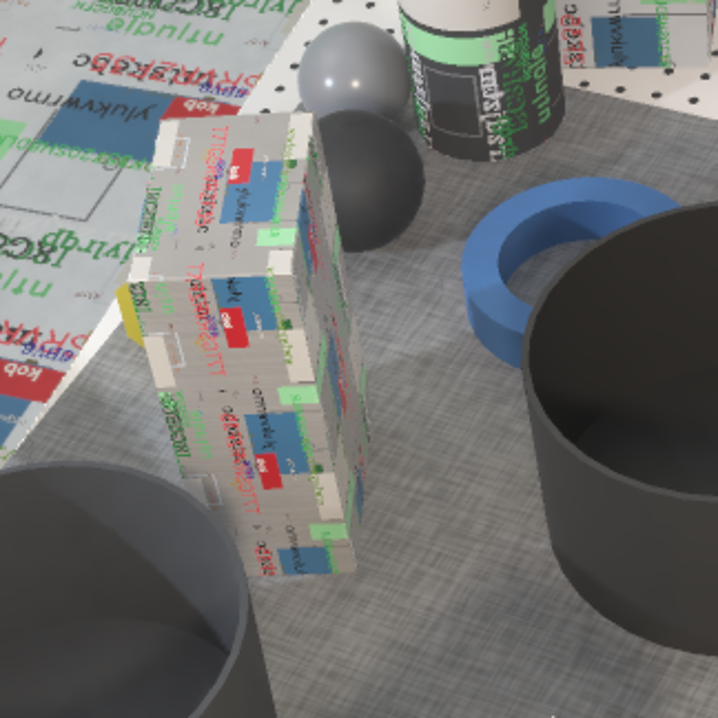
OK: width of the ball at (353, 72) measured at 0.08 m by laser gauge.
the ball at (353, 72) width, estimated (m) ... 0.08
